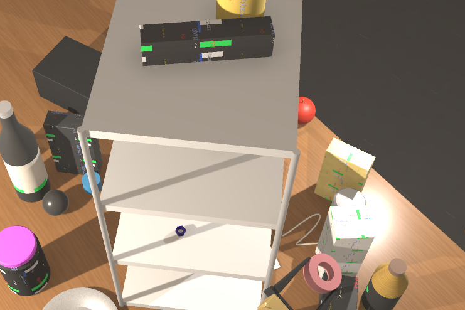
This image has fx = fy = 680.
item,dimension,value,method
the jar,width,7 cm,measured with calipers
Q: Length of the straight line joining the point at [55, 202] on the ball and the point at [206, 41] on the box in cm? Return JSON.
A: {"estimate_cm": 56.5}
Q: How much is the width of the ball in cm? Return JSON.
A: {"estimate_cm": 4.4}
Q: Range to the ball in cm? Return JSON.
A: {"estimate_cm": 118.8}
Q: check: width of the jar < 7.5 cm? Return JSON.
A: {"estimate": true}
